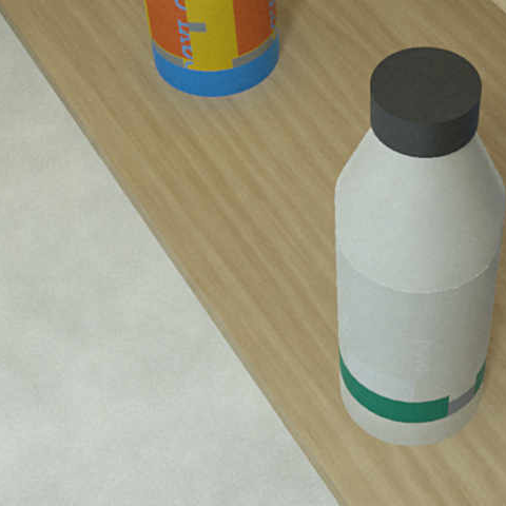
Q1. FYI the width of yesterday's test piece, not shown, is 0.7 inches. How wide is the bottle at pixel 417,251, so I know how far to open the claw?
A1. About 1.9 inches.

